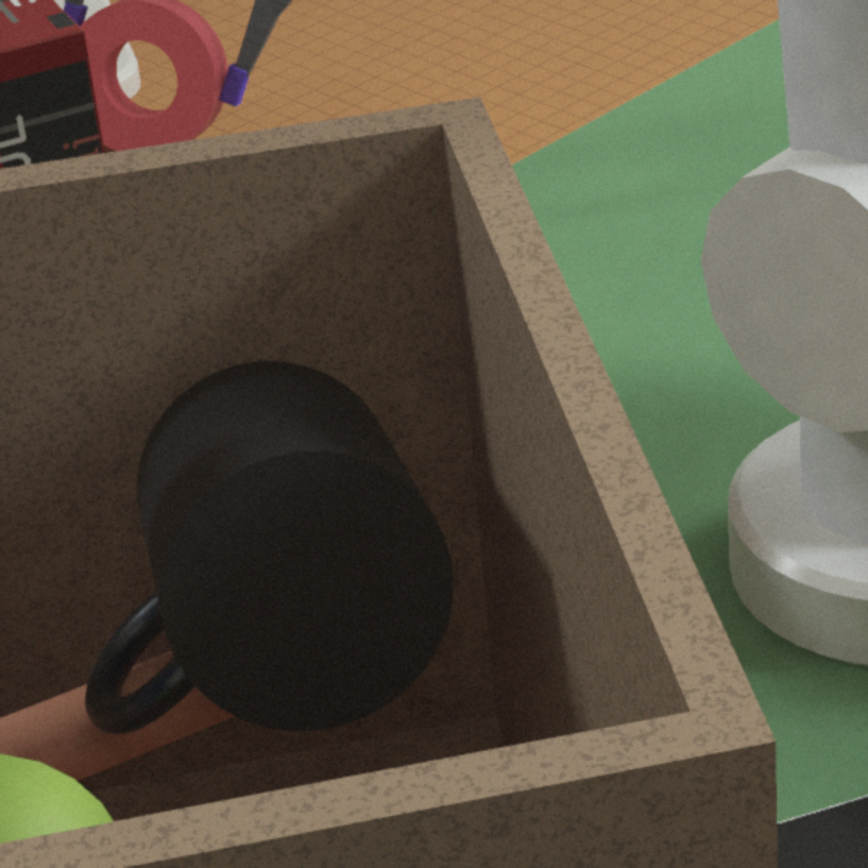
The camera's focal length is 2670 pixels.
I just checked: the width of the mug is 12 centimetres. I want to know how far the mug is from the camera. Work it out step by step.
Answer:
True span = 12.0 cm, as given
Endpoints: (143, 534), (450, 607)
Span in the image = √((450 - 143)² + (607 - 534)²) = 316 px
Depth = focal length × true span / span in the image = 2670 × 12.0 / 316 = 101.4 cm
